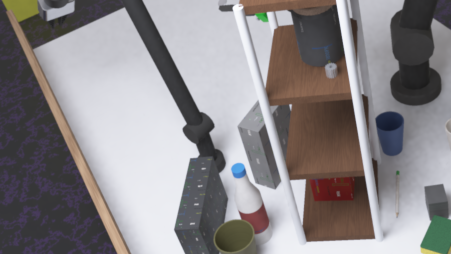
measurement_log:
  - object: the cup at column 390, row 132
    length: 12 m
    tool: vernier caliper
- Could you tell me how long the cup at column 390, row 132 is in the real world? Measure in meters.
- I think there's been a mix-up: it looks like 0.11 m, not 12 m.
